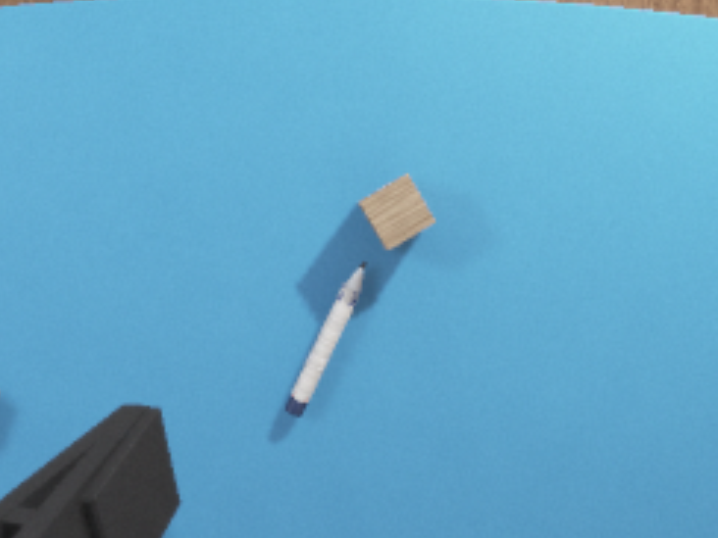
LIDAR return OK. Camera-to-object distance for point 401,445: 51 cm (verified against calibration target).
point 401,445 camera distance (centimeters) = 51
